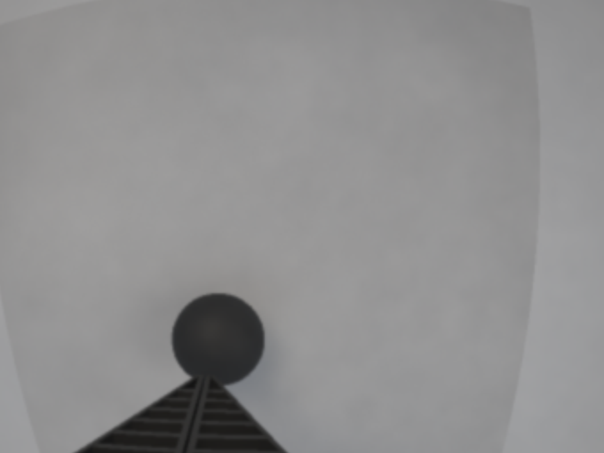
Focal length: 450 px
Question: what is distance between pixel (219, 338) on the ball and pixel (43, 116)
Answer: 0.133 metres

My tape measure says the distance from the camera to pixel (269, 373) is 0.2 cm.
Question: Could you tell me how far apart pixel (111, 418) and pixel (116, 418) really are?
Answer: 0.003 metres

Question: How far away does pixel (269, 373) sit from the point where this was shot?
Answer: About 0.204 metres, going by the photo. Is 0.2 cm a typo?

